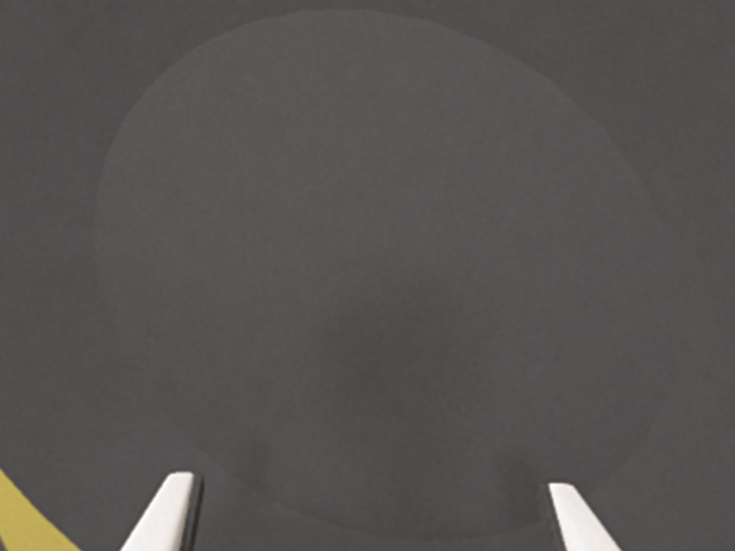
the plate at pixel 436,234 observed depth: 167 mm.
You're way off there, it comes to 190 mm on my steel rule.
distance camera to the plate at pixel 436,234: 190 mm.
